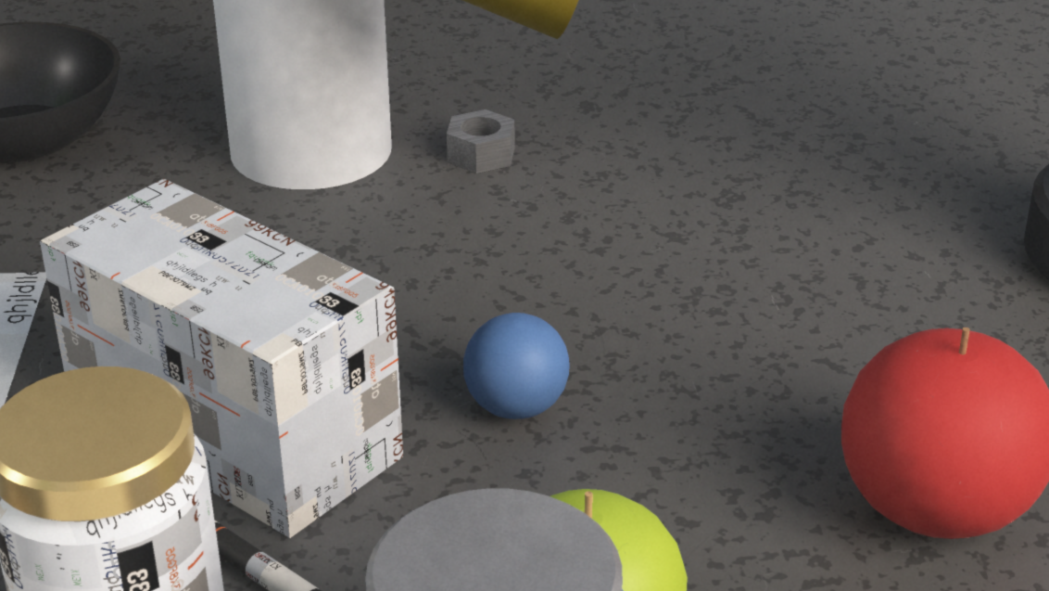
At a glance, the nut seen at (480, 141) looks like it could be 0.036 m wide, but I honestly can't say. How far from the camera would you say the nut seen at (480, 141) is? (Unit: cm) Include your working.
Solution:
True size ≈ 3.3 cm
Endpoints: (447, 141), (513, 141)
Size in pixels = 513 − 447 = 66 px
Focal length ≈ 1750 px
Distance from the camera = focal length × true size ÷ size in pixels = 1750 × 3.3 ÷ 66 = 87.5 cm
